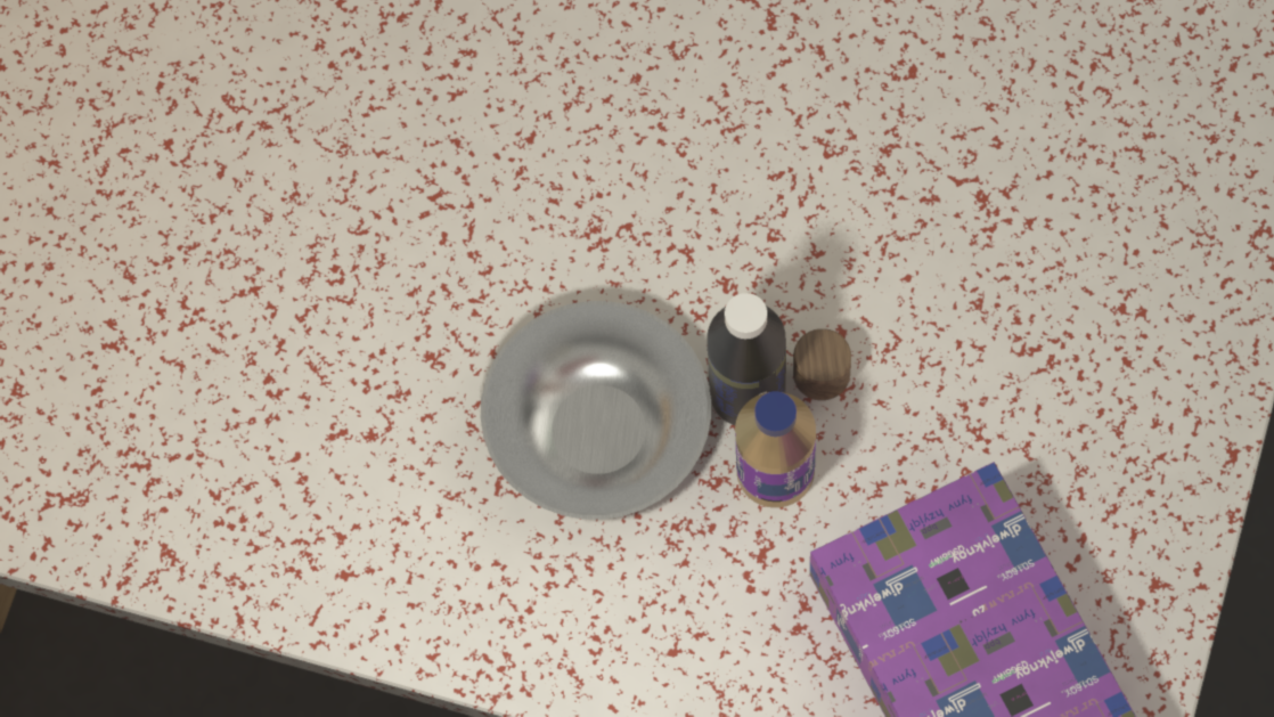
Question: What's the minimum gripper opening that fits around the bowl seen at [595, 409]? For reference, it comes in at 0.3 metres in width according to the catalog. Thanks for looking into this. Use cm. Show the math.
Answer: Physical span = 30.0 cm, as given
No estimate is needed, so the answer is 30.0 cm.
